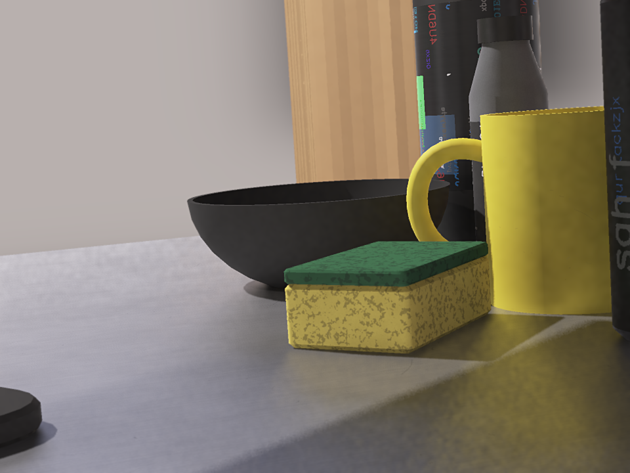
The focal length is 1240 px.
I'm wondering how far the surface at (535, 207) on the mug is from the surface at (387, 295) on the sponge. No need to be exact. Just about 10 cm.
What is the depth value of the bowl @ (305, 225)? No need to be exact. The bowl @ (305, 225) sits about 61 cm away.
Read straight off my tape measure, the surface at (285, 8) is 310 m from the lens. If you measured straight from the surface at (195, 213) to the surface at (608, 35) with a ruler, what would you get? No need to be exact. It comes to 27 cm.
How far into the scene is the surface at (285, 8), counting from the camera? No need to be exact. About 310 cm, going by the photo. Is 310 m a typo?
